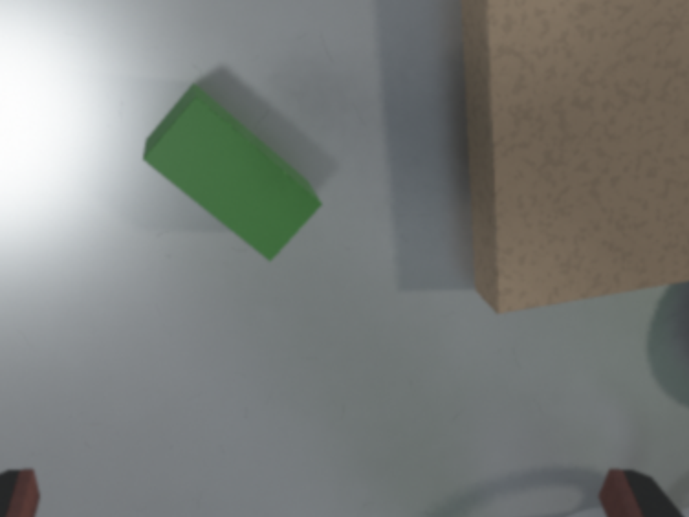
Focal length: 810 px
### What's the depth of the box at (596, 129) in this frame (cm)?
30 centimeters.

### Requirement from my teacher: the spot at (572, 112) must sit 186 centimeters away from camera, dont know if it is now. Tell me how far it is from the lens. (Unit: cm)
29 centimeters.

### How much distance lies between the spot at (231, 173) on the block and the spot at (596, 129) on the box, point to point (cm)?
13 centimeters.

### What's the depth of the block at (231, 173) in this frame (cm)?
27 centimeters.

